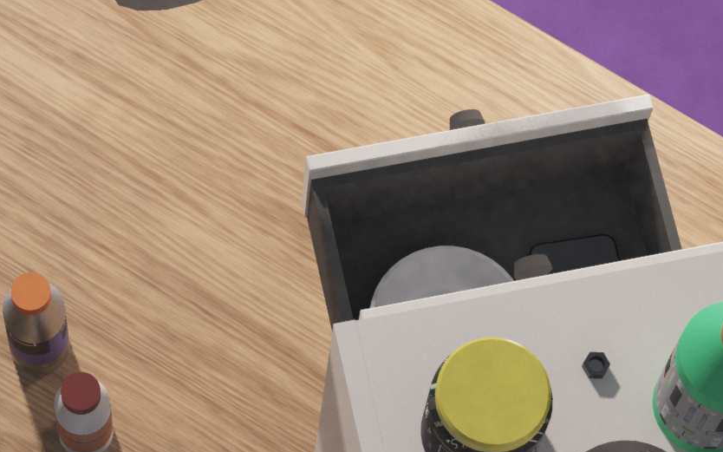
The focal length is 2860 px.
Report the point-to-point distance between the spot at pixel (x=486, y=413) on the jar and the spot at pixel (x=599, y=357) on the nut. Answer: ~0.14 m
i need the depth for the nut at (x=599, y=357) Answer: ~1.92 m
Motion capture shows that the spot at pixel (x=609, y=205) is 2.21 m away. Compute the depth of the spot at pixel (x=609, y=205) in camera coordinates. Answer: 2.21 m
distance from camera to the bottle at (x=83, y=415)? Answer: ~2.17 m
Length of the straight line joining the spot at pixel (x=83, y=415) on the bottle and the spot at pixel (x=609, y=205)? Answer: ~0.43 m
